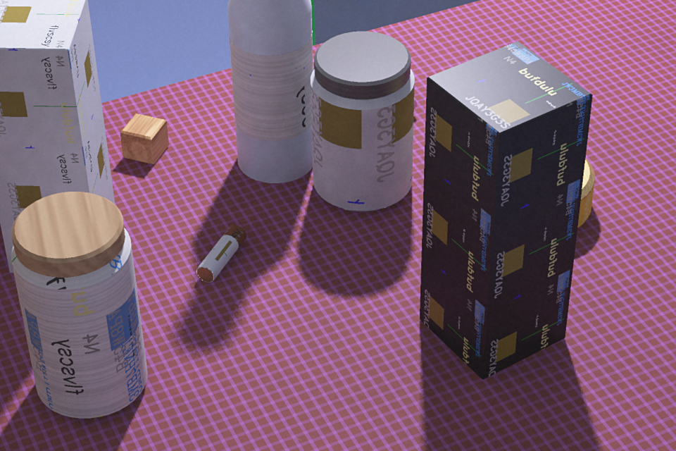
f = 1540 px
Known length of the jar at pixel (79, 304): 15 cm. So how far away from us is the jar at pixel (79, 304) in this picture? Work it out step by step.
True span = 15.0 cm (as stated)
Opposite edges: (63, 193), (92, 417)
Span in the image = sqrt((92 - 63)**2 + (417 - 193)**2) = 226 px
Depth = focal length * true span / span in the image = 1540 * 15.0 / 226 = 102.2 cm
